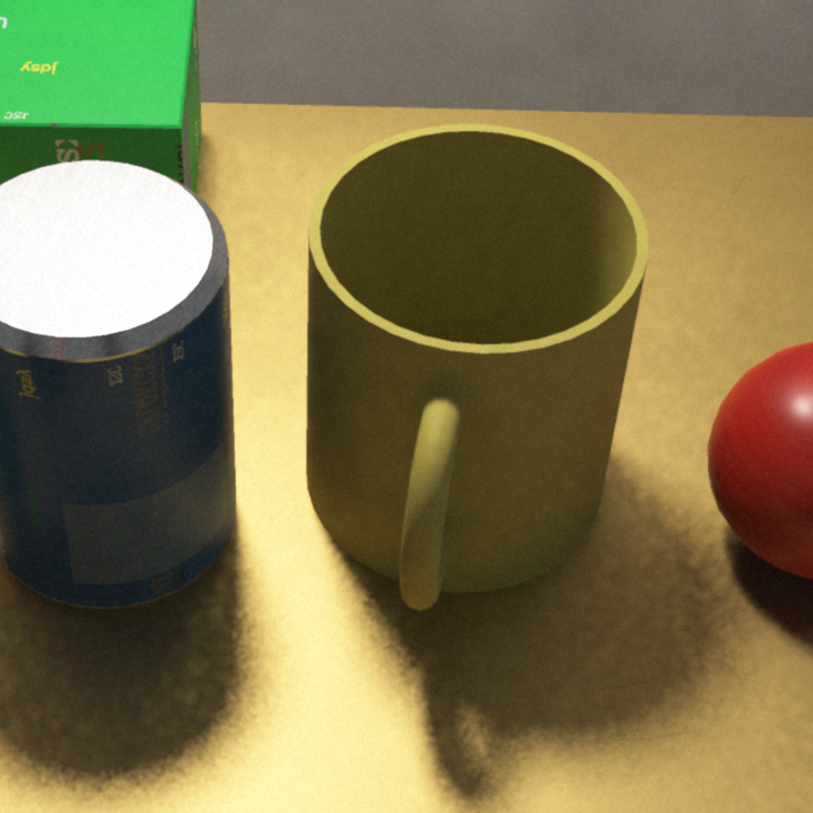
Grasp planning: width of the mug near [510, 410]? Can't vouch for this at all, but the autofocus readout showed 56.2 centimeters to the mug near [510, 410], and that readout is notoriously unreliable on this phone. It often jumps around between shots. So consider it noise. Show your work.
Depth: about 50.4 cm
Endpoints: (308, 365), (626, 368)
Apparent size = sqrt((626 - 308)^2 + (368 - 365)^2) = 318 px
Focal length: about 1870 px
Physical size = depth * apparent size / focal length = 50.4 * 318 / 1870 = 8.6 cm
